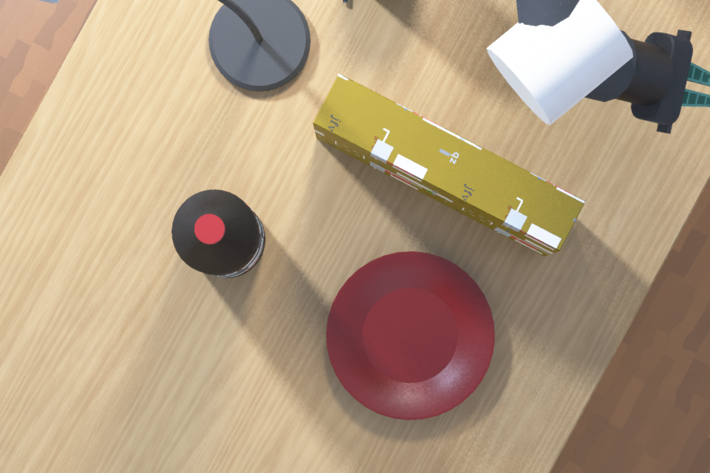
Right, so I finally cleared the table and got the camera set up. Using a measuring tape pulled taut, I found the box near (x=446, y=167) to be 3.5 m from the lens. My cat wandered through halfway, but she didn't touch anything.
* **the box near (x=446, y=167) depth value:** 3.5 m
